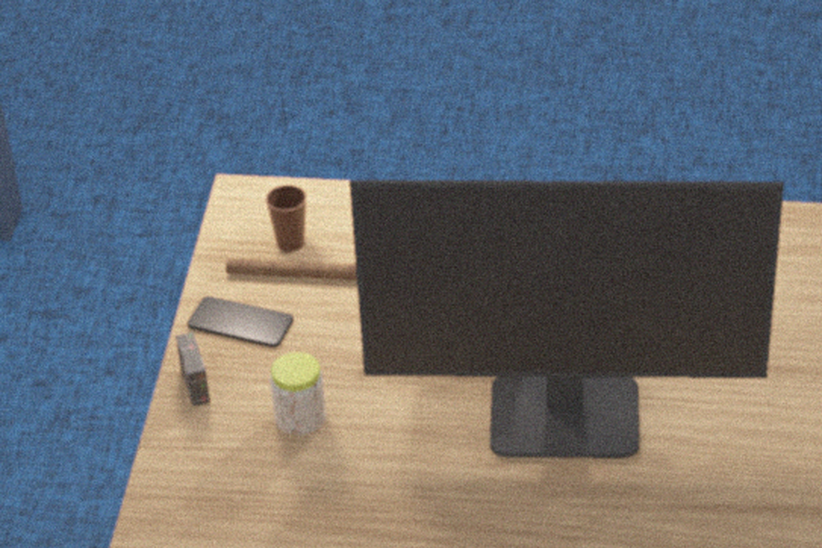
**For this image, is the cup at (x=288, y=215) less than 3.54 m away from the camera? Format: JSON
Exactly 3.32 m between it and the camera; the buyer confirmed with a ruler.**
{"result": true}

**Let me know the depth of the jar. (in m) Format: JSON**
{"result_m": 3.05}

